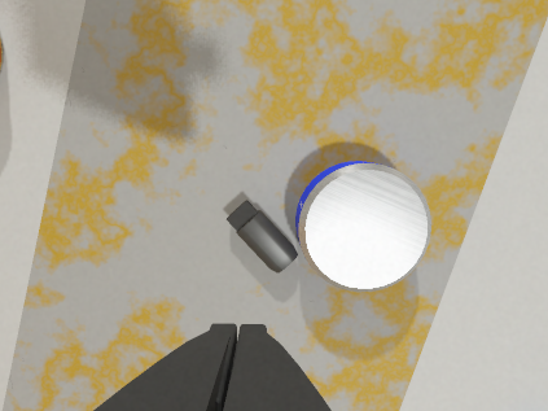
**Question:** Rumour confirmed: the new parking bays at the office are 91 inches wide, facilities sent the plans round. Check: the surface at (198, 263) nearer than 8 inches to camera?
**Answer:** nope

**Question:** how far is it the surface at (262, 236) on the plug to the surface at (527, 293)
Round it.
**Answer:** The direct distance between the surface at (262, 236) on the plug and the surface at (527, 293) works out to 8 inches.

